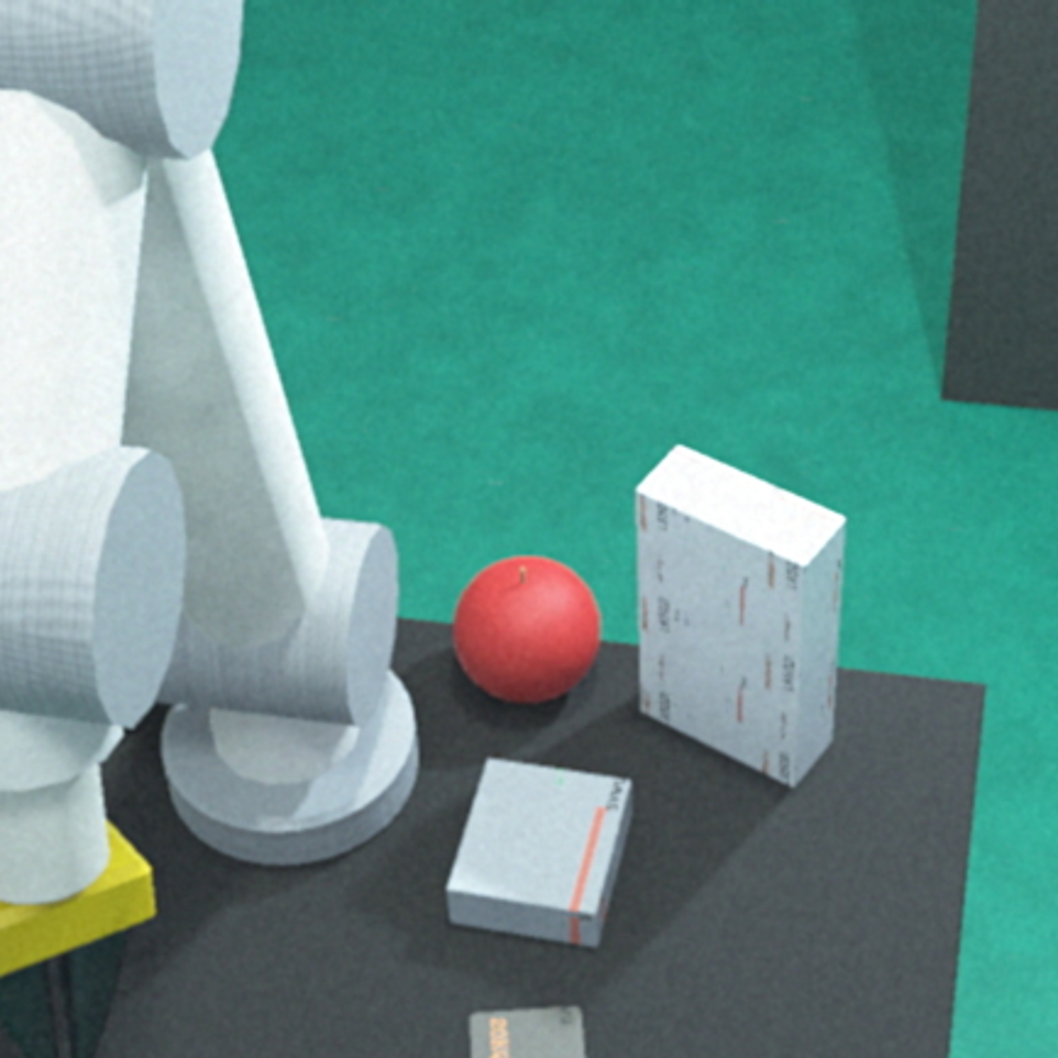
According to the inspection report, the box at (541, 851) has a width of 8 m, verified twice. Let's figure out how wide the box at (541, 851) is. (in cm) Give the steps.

8 m can't be right, so I'll go by the picture.
Depth: about 126.9 cm
Endpoints: (463, 838), (618, 864)
Apparent size = sqrt((618 - 463)^2 + (864 - 838)^2) = 157 px
Focal length: about 2530 px
Real size = depth * apparent size / focal length = 126.9 * 157 / 2530 = 7.9 cm
